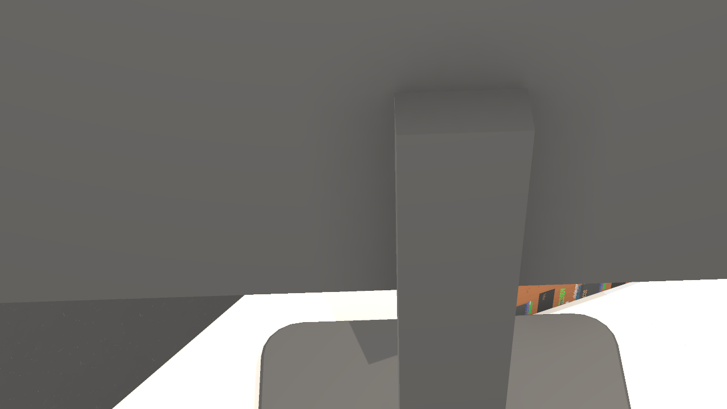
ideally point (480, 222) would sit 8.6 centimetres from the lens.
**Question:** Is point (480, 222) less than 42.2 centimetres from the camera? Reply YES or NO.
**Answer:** NO

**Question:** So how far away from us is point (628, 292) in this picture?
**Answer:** Roughly 77.1 centimetres.

